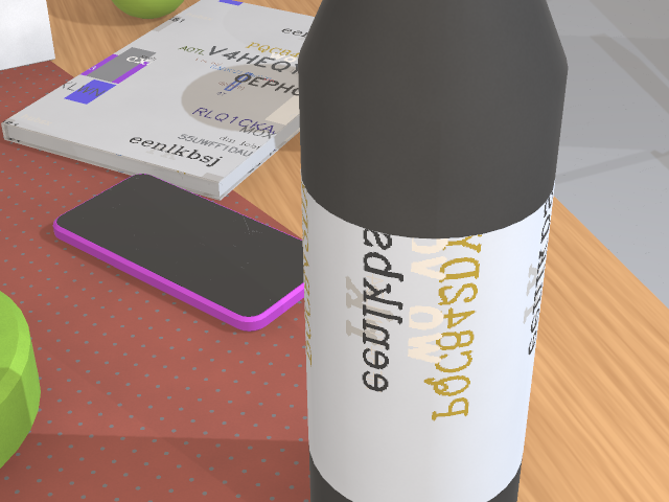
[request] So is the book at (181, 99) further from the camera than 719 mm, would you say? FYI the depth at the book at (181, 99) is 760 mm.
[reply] yes
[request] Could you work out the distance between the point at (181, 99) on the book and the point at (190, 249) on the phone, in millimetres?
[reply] 175
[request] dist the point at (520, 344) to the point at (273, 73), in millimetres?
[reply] 450
